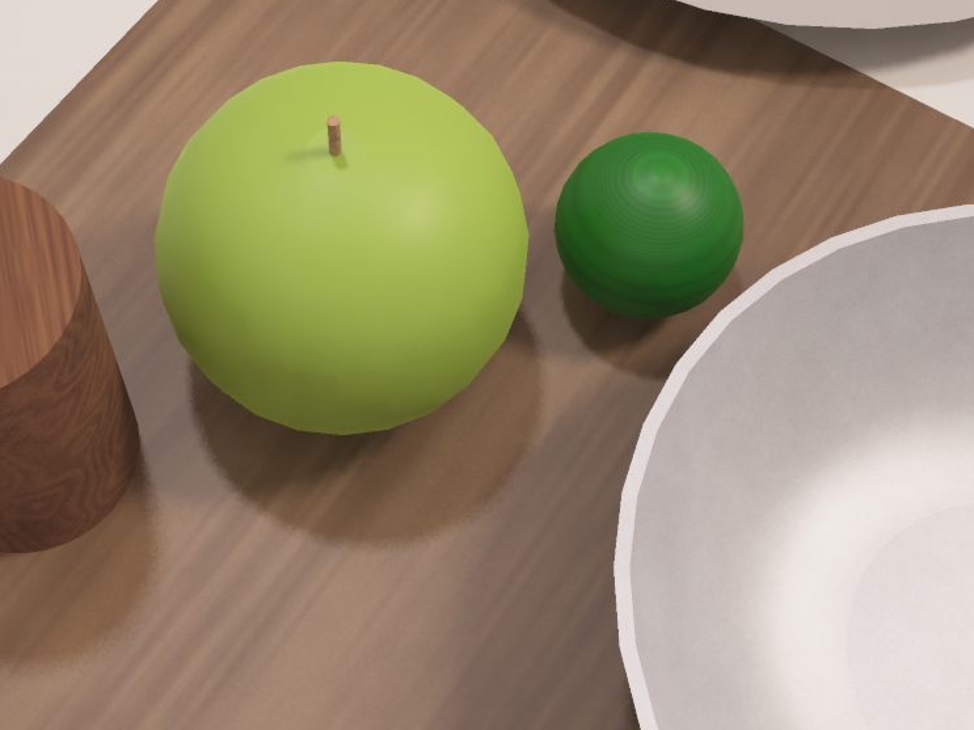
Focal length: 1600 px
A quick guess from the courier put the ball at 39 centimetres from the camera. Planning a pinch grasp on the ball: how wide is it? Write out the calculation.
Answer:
Depth ≈ 35.8 cm
Edges: (555, 226), (742, 226)
Size in pixels = 742 - 555 = 187 px
True size = depth * size in pixels / focal length = 35.8 * 187 / 1600 = 4.2 cm
